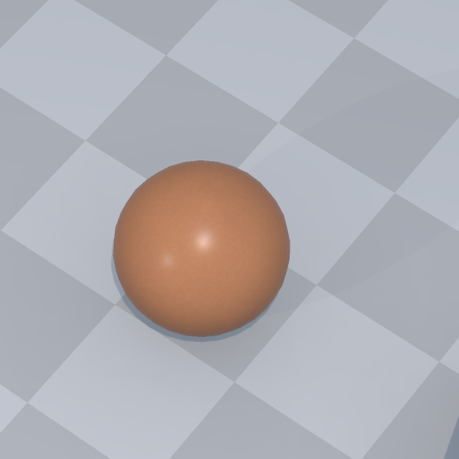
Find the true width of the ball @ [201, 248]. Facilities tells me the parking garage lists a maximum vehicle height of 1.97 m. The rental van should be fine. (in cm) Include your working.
Distance from the camera ≈ 58.9 cm
Opposite edges: (139, 310), (263, 186)
Size in the image = sqrt((263 - 139)^2 + (310 - 186)^2) = 175 px
Focal length ≈ 2460 px
Physical size = distance from the camera * size in the image / focal length = 58.9 * 175 / 2460 = 4.2 cm
